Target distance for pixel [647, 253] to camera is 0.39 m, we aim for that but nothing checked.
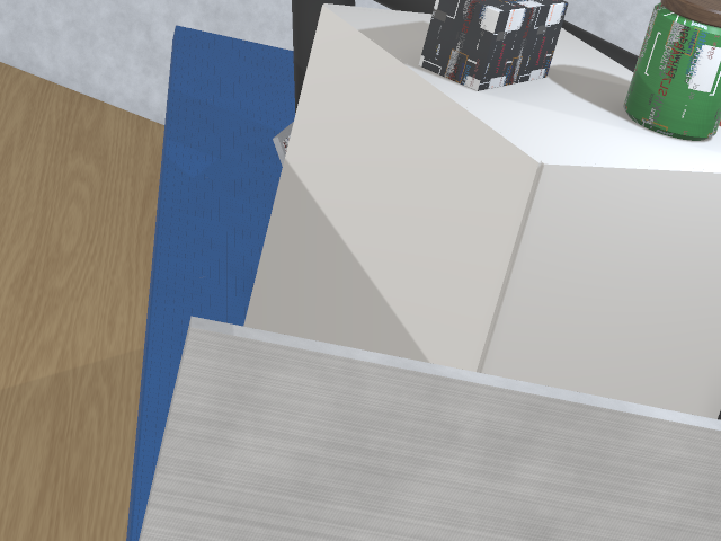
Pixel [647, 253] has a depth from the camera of 1.66 m.
